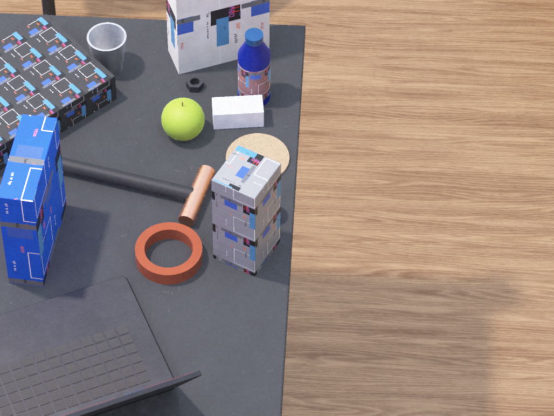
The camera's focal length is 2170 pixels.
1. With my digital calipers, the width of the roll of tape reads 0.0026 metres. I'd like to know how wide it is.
It looks closer to 0.1 metres, so I'd double-check that 0.0026 metres.
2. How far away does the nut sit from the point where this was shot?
3.63 metres
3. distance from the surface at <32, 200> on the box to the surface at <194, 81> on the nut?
0.53 metres
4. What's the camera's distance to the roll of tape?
3.35 metres
